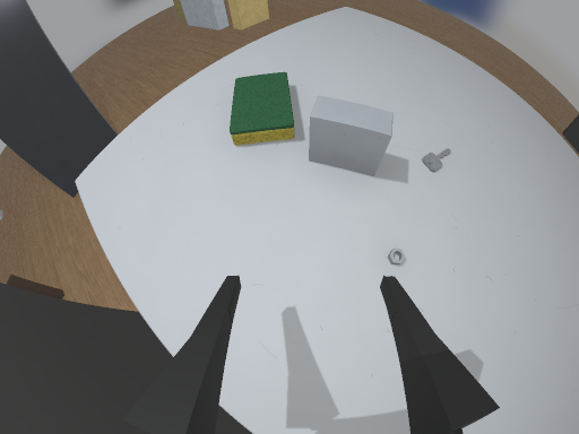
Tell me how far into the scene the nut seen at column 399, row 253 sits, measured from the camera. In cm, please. Maybe 19.1 cm.
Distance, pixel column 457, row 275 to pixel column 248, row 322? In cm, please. That's roughly 19.4 cm.
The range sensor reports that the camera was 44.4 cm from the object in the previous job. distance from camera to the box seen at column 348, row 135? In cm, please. Around 18.6 cm.
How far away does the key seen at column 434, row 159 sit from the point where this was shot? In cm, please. Around 22.9 cm.
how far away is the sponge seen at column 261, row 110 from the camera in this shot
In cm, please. 23.8 cm from the camera.
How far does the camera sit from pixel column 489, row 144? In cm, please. 24.3 cm, roughly.
